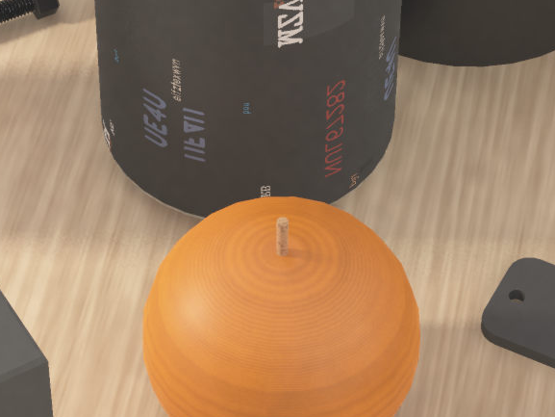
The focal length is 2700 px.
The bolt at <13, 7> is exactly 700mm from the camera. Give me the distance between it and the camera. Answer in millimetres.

700mm

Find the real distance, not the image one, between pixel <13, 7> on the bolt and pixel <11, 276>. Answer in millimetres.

86mm

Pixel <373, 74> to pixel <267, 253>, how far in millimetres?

75mm

